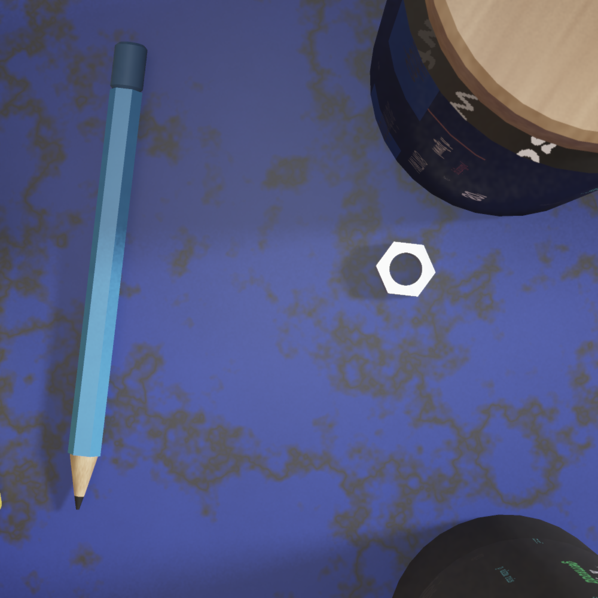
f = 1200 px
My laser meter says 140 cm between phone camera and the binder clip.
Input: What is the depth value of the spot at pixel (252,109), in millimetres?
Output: About 383 mm.
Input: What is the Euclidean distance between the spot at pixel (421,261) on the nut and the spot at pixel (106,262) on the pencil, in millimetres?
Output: That's roughly 98 mm.
